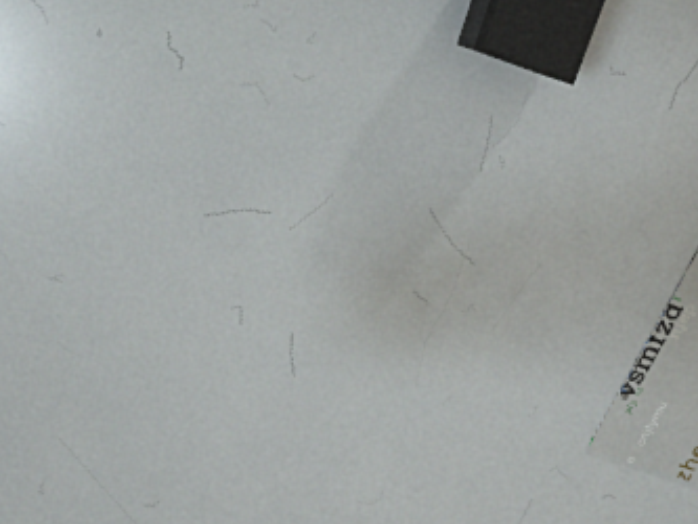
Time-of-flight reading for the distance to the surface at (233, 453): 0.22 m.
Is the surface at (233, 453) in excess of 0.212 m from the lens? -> Yes
